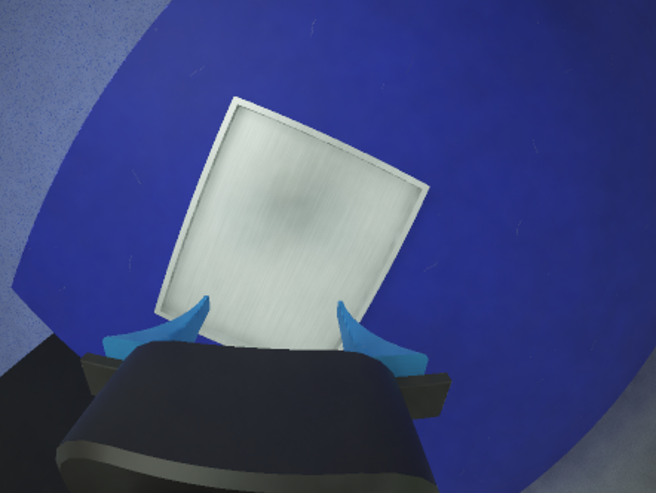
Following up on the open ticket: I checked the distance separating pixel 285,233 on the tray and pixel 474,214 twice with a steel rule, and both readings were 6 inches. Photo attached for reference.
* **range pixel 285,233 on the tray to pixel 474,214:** 6 inches
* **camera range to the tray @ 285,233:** 9 inches
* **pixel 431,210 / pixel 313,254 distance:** 4 inches
